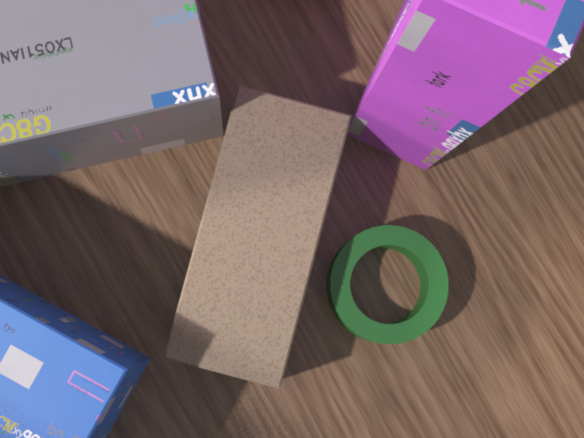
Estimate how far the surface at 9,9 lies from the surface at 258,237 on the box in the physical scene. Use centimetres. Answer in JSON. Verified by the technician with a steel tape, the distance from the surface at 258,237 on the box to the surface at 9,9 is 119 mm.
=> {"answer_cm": 11.9}
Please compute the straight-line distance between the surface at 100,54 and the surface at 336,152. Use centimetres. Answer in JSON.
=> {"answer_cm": 9.5}
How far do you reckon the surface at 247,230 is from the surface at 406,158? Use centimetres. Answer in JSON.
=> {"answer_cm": 8.2}
